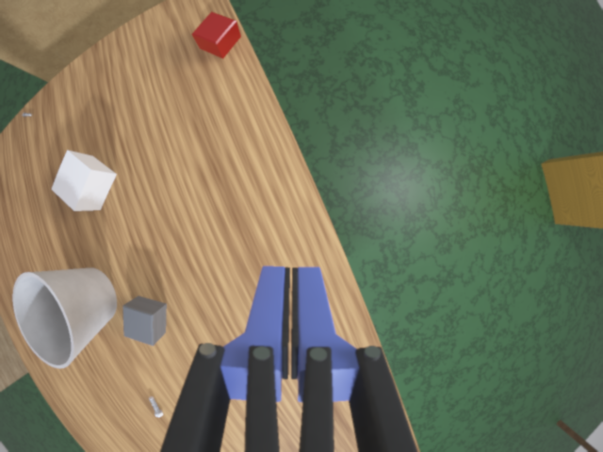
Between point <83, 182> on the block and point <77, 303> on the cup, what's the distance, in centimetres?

Approx. 10.1 centimeters

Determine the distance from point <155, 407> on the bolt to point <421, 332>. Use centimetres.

Approx. 121 centimeters

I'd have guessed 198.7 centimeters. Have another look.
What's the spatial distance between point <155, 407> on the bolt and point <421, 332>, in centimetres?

Approx. 121 centimeters

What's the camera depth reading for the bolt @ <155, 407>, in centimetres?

Approx. 23.4 centimeters

